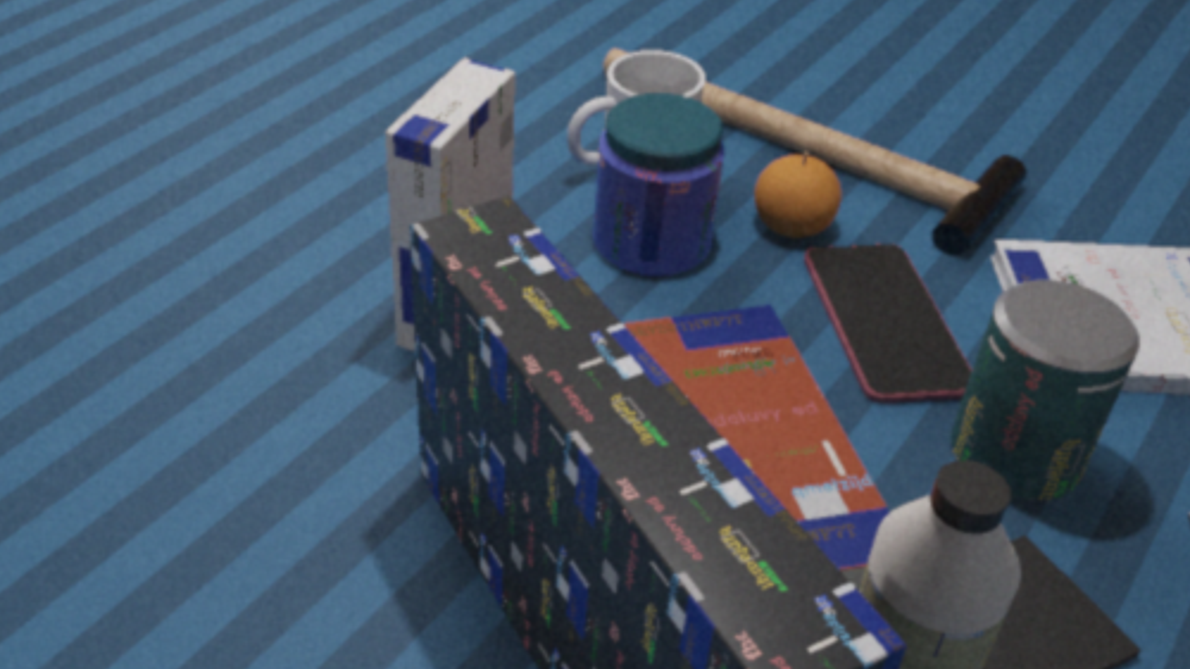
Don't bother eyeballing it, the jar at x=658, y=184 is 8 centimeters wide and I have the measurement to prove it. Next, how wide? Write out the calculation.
Actual size = 8.0 cm (as stated)
So the width is 8.0 cm.
